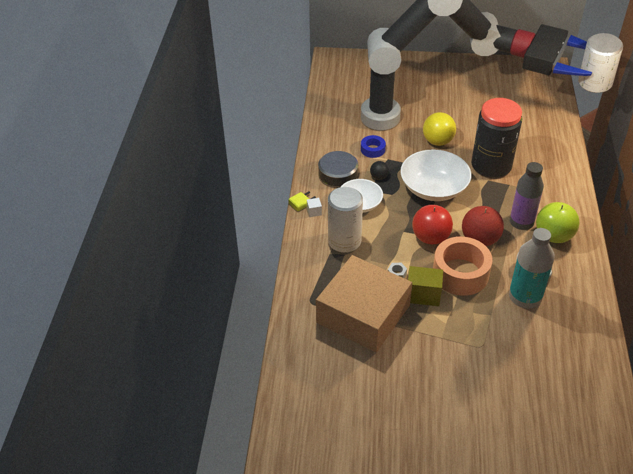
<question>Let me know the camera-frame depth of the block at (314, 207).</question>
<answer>1.66 meters</answer>
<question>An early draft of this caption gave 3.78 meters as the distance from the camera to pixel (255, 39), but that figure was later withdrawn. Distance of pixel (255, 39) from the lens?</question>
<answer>3.71 meters</answer>
